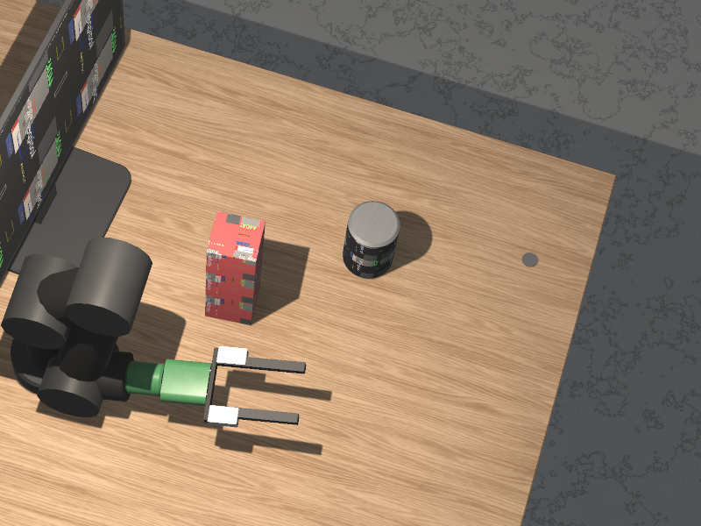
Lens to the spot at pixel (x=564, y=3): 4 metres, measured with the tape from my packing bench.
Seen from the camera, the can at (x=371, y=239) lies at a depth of 2.59 metres.
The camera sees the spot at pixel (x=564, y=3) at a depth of 4 metres.
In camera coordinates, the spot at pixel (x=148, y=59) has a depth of 2.81 metres.
